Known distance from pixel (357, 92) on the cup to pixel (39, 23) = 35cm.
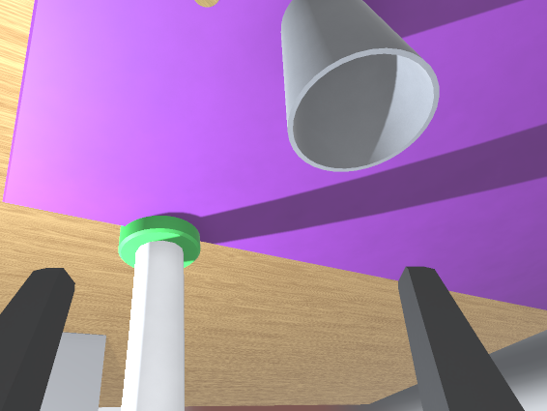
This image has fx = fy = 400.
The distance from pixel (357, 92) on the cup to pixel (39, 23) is 35cm.
